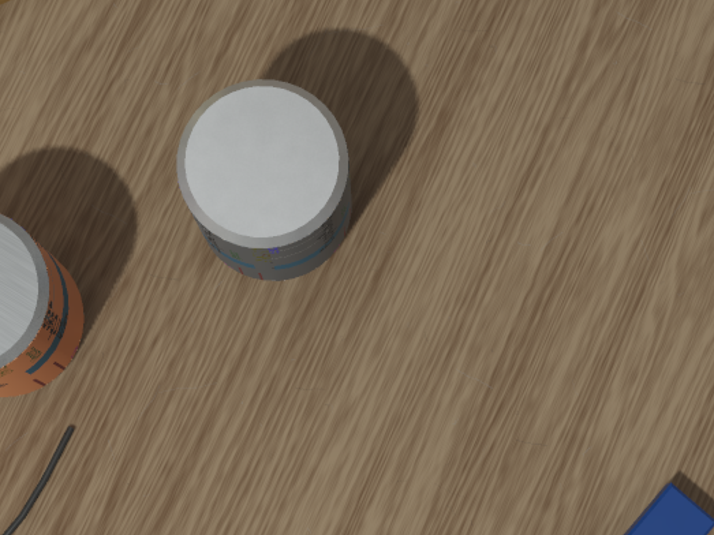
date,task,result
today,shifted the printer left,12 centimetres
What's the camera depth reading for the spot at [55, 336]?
about 88.6 centimetres
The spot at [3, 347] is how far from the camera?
about 84.3 centimetres
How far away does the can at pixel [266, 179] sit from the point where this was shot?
about 85.2 centimetres
